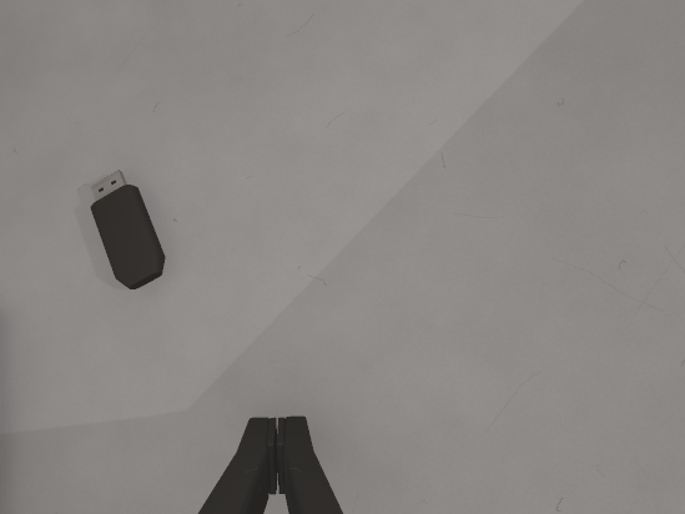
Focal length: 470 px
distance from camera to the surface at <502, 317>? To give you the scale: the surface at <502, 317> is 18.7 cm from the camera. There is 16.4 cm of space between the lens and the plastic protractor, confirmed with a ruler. 18.7 cm, going by the figure you gave.
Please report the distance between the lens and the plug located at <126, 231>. 20.9 cm.
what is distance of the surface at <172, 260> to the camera Depth: 21.4 cm.
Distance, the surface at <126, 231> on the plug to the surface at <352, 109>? I get 11.6 cm.
